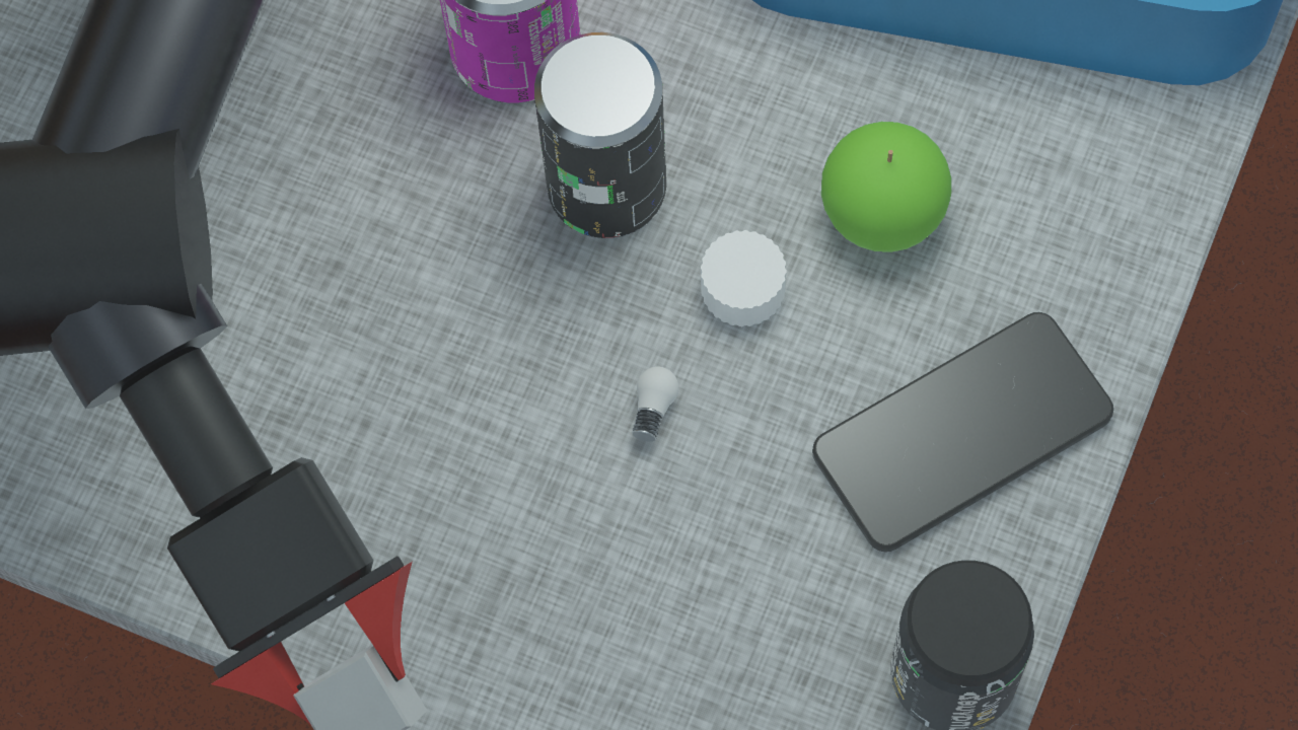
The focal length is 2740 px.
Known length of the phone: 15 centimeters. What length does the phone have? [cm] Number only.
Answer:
15
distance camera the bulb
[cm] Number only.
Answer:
143
